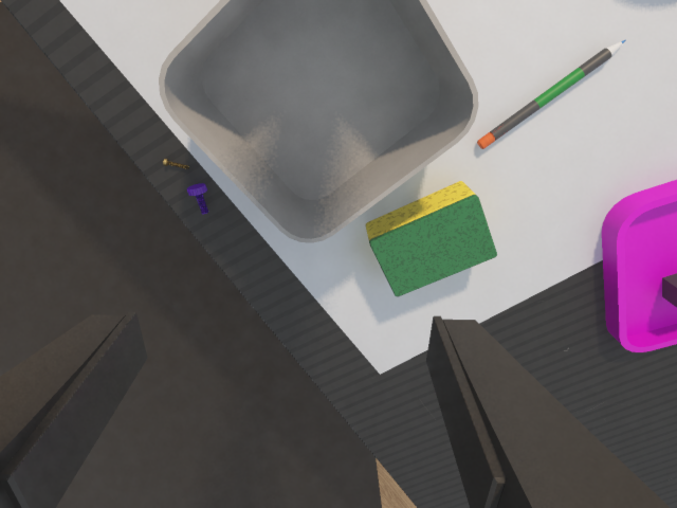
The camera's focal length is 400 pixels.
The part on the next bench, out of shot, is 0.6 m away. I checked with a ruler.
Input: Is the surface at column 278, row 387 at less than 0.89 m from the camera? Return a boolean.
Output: False
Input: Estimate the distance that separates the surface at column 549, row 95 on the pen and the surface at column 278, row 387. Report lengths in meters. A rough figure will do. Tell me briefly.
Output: 0.98 m
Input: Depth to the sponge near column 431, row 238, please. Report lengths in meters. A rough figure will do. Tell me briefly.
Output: Somewhere near 0.3 m.
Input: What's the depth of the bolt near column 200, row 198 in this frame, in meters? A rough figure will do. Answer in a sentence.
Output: The camera is 0.32 m from the bolt near column 200, row 198.
